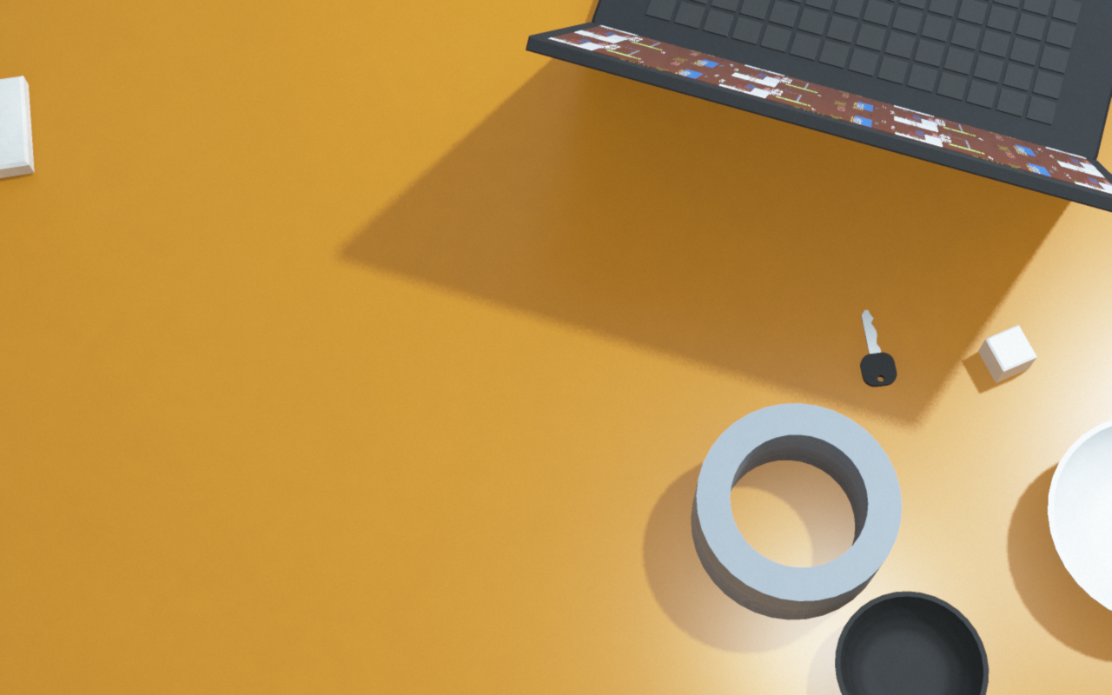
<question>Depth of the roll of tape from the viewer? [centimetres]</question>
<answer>In camera coordinates, the roll of tape has a depth of 99.1 centimeters.</answer>
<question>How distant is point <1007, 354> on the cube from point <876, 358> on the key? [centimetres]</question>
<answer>Measured point to point, point <876, 358> on the key and point <1007, 354> on the cube are 7.6 centimeters apart.</answer>
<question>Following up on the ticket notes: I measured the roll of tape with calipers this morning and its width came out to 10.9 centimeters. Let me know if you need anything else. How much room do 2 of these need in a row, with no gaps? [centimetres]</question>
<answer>That would be 21.8 centimeters.</answer>
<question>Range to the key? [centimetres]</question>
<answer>The z-distance from the camera to the key is 101.8 centimeters.</answer>
